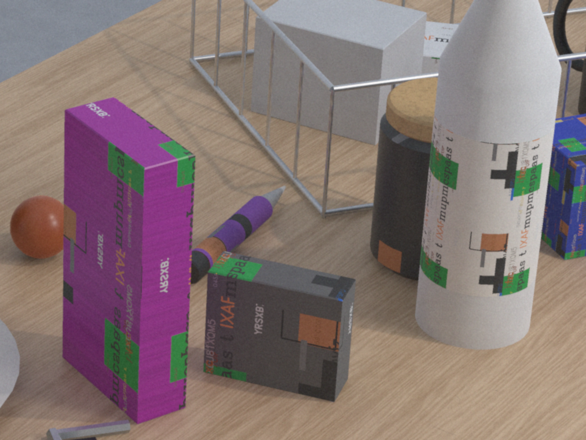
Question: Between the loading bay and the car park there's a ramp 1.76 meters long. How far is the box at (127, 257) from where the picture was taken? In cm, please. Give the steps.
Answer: Real size ≈ 18.8 cm
Edges: (127, 414), (130, 108)
Apparent size = √((130 - 127)² + (414 - 108)²) = 306 px
Focal length ≈ 2310 px
Depth = focal length × real size / apparent size = 2310 × 18.8 / 306 = 141.9 cm
